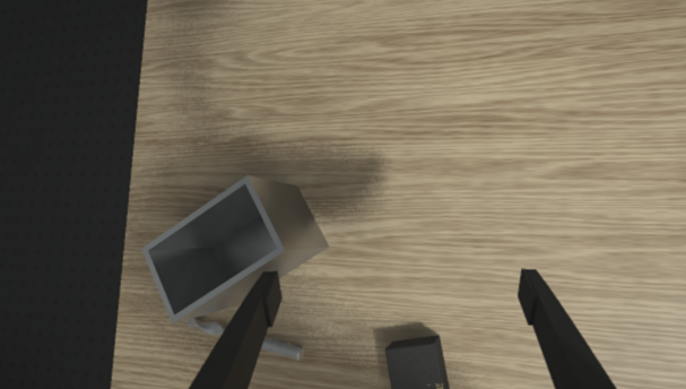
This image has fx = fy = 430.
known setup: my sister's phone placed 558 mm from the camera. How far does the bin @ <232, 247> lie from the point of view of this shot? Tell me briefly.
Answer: About 417 mm from the camera.
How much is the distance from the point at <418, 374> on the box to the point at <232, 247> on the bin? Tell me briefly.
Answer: Roughly 204 mm.
